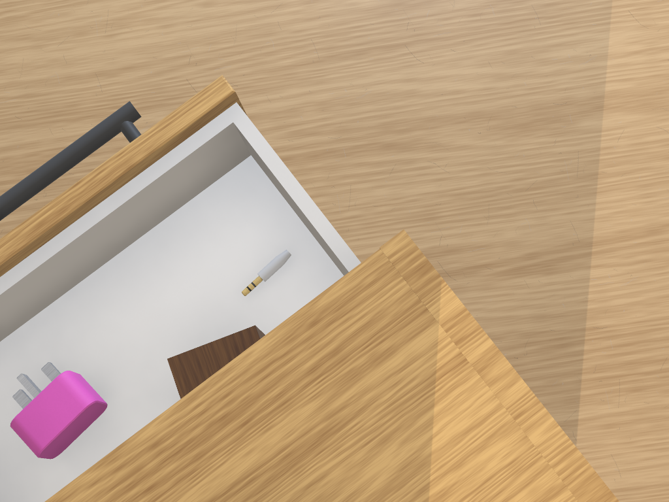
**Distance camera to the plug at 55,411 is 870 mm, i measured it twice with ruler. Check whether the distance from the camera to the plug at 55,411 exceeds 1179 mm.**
no

